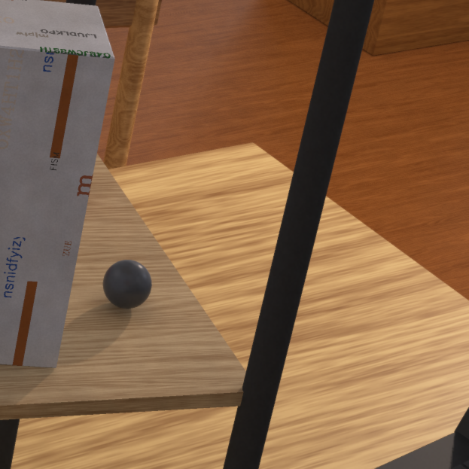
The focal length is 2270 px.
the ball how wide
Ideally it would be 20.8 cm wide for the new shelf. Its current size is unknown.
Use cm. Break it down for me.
Distance ~ 117.9 cm
Edges: (110, 267), (144, 301)
Size in pixels = sqrt((144 - 110)**2 + (301 - 267)**2) = 48 px
Actual size = distance * size in pixels / focal length = 117.9 * 48 / 2270 = 2.5 cm
